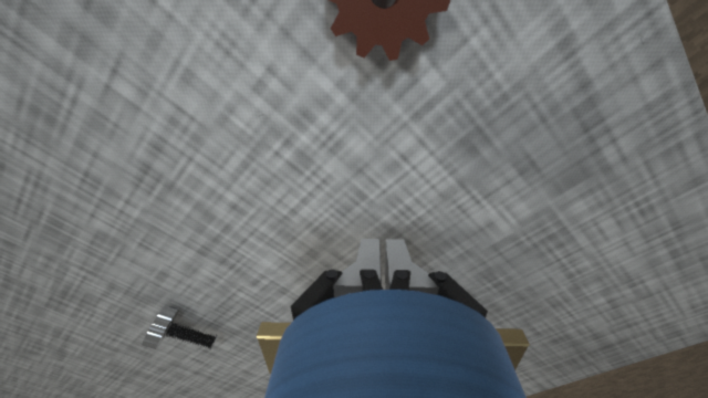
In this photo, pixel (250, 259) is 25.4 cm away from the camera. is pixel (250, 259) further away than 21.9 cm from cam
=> yes
